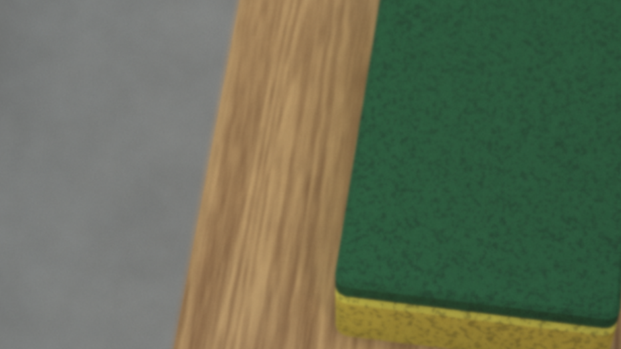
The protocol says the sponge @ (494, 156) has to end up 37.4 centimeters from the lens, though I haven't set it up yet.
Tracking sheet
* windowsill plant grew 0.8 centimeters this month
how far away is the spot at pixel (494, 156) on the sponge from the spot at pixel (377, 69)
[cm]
3.2
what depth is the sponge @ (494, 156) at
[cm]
40.2
